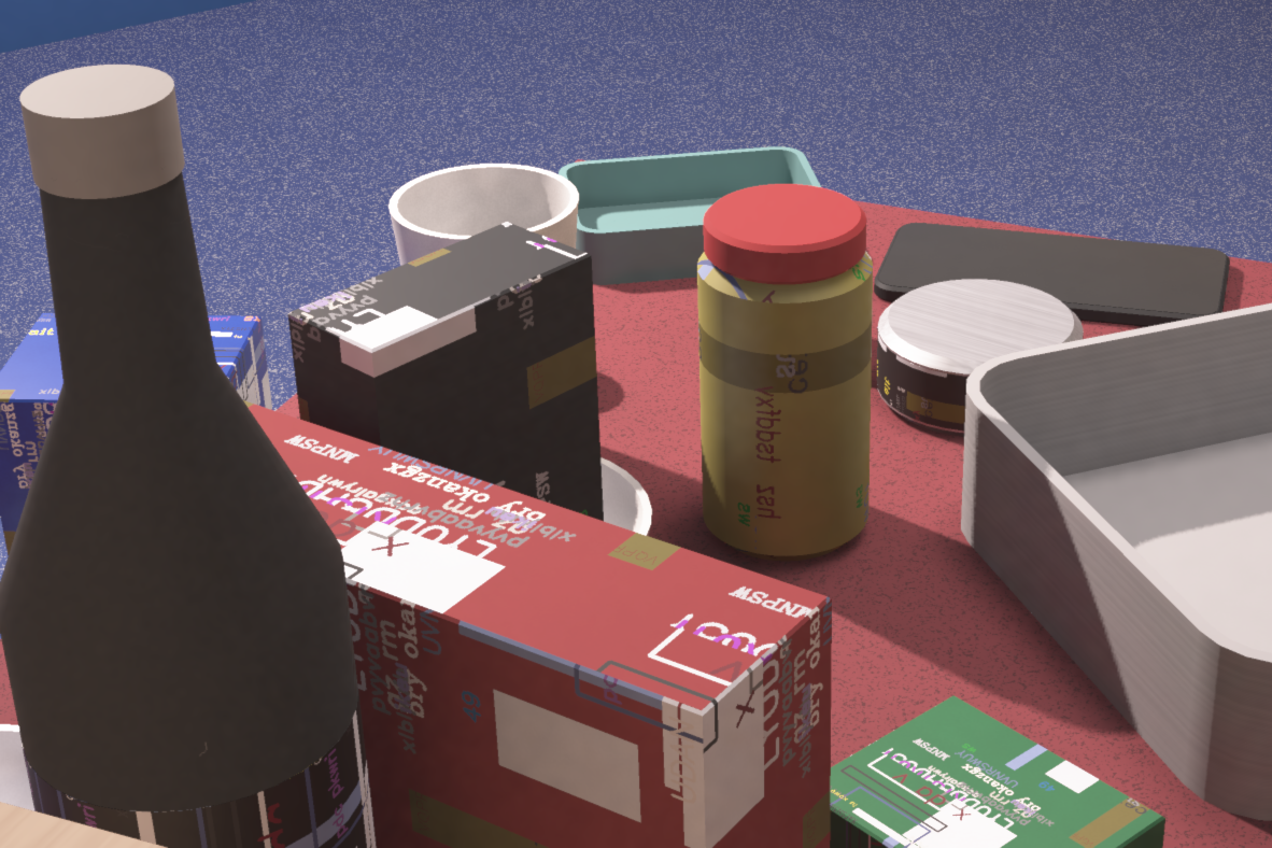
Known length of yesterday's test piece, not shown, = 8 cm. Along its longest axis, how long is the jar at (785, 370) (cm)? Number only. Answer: 14
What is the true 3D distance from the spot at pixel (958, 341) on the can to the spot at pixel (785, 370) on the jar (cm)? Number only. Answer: 15
